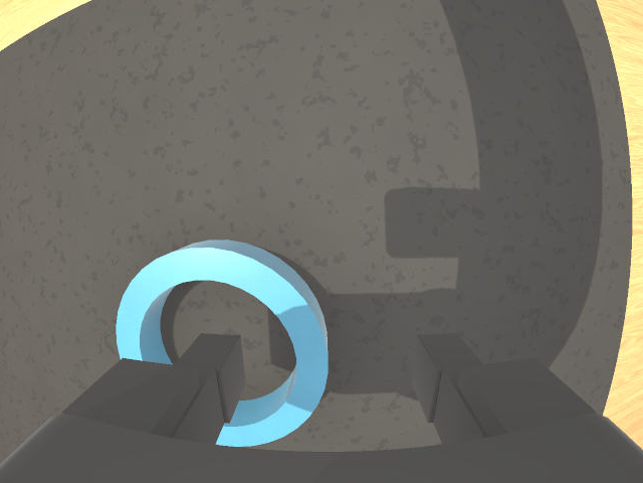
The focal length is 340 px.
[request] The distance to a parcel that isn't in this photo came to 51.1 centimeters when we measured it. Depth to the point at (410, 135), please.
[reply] 15.1 centimeters
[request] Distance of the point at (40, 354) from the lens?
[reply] 17 centimeters
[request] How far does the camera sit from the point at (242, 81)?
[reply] 14.8 centimeters
